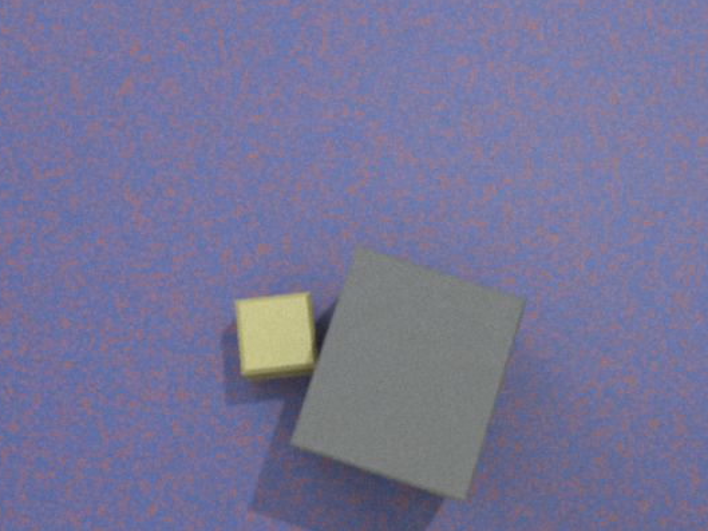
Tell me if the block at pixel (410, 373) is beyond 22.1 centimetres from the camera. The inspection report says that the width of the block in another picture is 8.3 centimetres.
Yep
